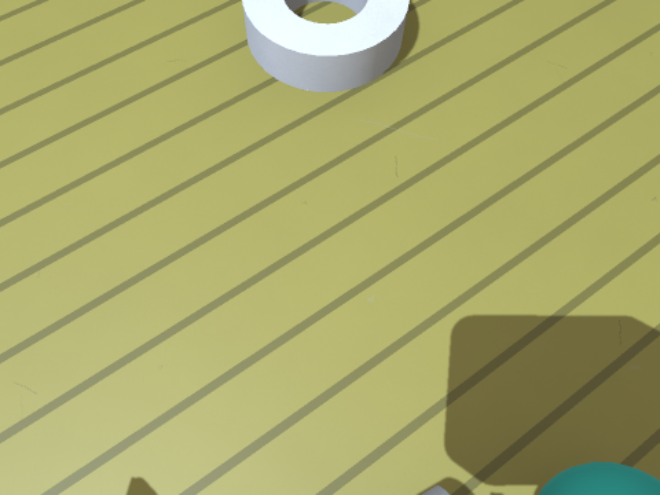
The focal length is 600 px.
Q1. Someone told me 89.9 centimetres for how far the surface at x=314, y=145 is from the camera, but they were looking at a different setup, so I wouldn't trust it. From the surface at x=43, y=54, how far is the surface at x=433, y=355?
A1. 18.3 centimetres.

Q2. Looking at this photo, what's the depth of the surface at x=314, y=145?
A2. 21.3 centimetres.

